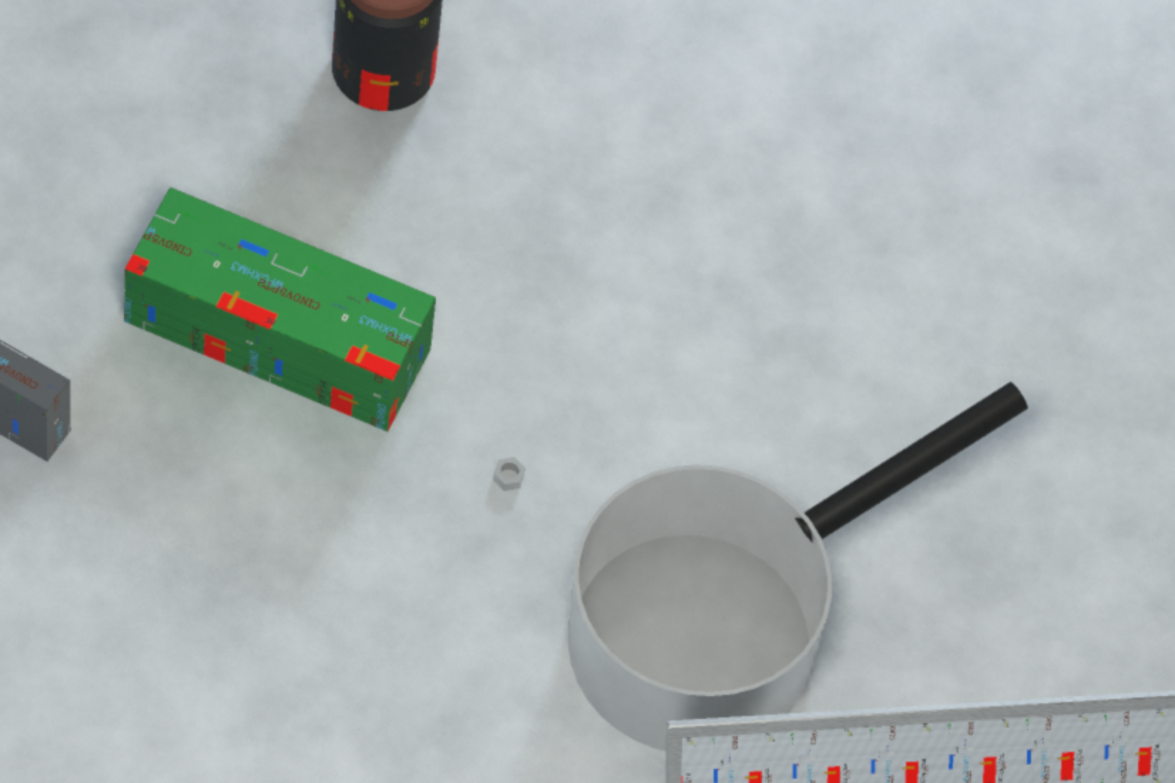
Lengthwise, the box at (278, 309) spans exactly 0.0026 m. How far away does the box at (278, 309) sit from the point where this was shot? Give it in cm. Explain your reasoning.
0.0026 m can't be right, so I'll go by the picture.
Actual size: about 20.8 cm
Edge pixels: (136, 249), (421, 368)
Size in pixels = sqrt((421 - 136)^2 + (368 - 249)^2) = 309 px
Focal length: about 6020 px
Distance from the camera = focal length * actual size / size in pixels = 6020 * 20.8 / 309 = 405.2 cm
